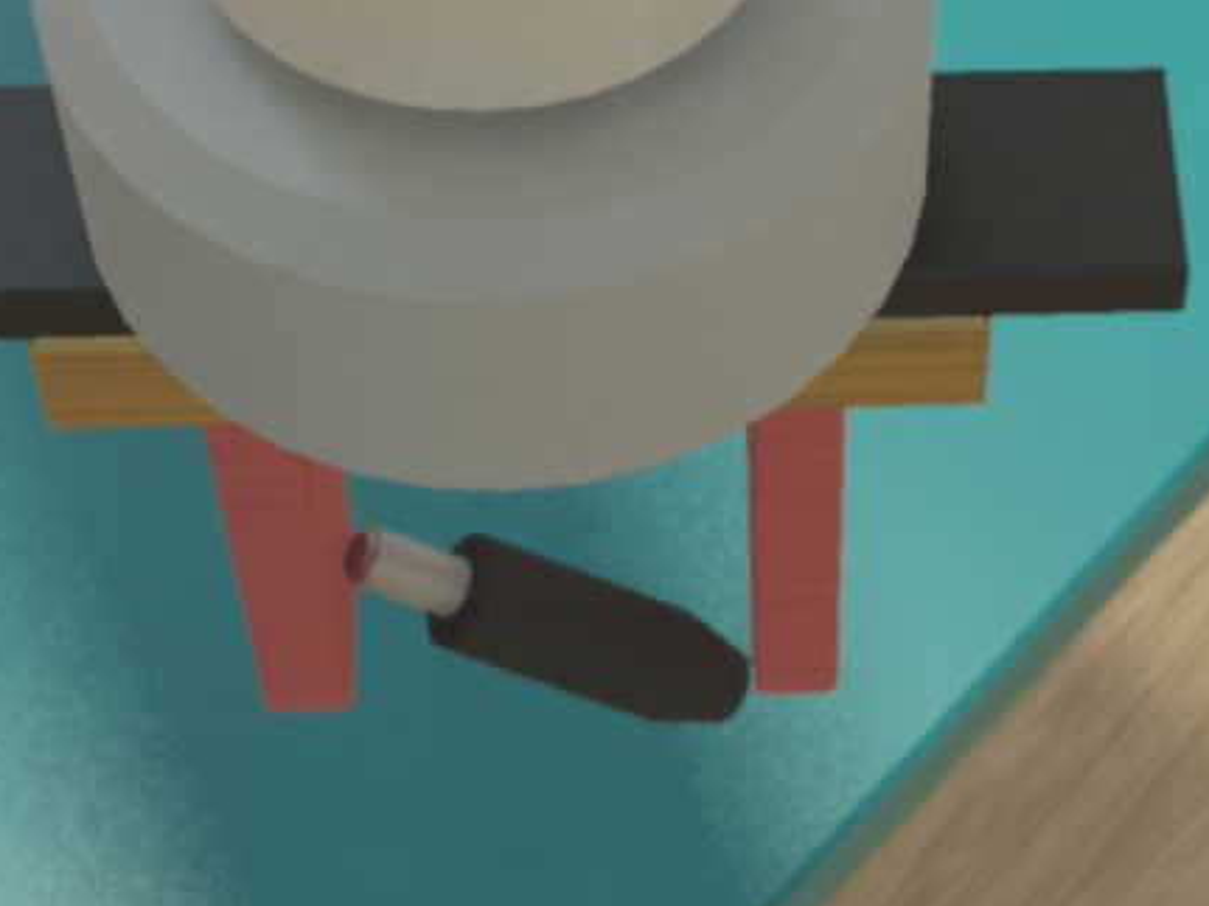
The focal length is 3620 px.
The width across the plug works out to 11 millimetres.
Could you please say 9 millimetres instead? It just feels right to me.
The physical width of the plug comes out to 11 millimetres.
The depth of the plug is 327 millimetres.
